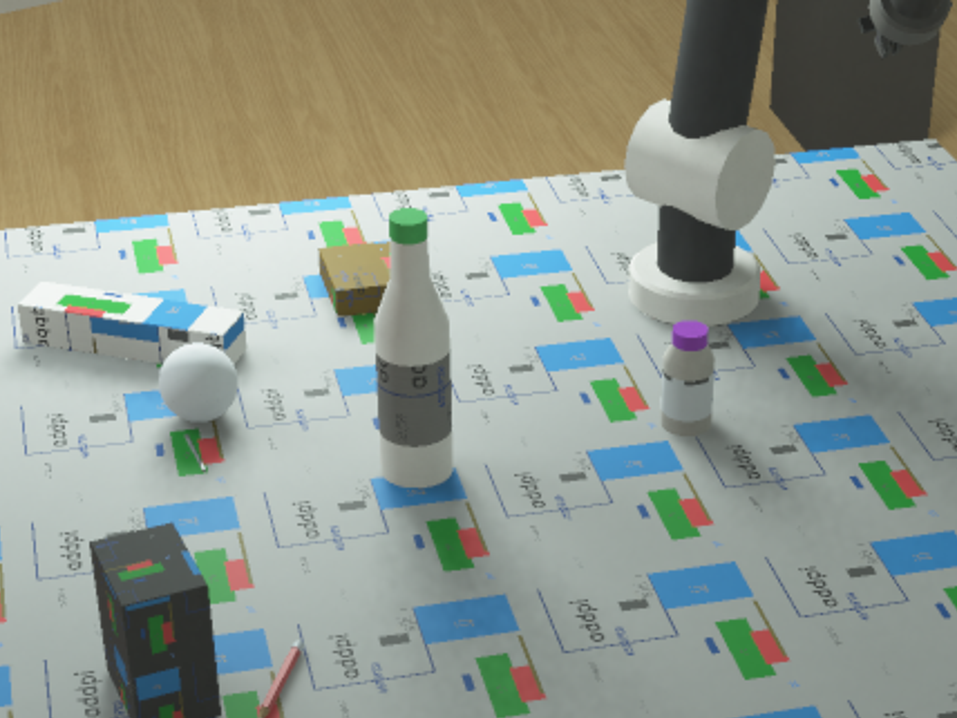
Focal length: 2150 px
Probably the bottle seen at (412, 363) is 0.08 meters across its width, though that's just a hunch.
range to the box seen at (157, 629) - 1.45 meters
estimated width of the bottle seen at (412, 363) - 0.06 meters
